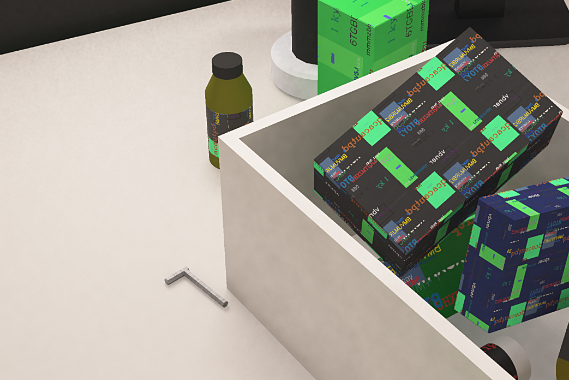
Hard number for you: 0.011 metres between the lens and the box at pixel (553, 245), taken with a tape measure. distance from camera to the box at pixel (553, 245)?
About 0.891 metres, going by the photo. Is 0.011 metres a typo?

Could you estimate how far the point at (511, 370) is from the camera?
0.985 metres

